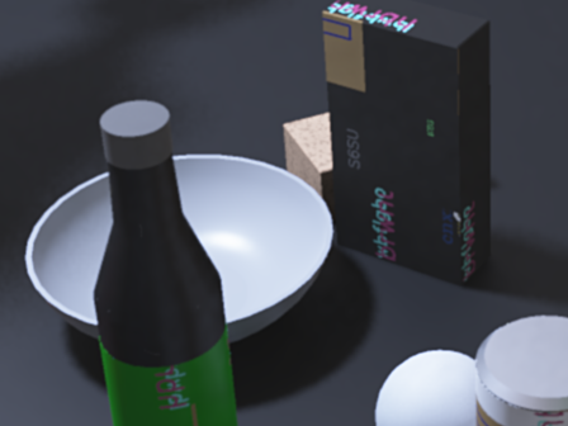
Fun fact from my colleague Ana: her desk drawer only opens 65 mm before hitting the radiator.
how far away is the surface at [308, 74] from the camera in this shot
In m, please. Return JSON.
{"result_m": 1.233}
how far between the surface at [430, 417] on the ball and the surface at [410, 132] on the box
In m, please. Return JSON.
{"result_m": 0.2}
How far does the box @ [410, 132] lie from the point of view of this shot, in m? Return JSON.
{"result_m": 0.969}
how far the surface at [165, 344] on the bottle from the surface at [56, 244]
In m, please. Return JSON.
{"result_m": 0.257}
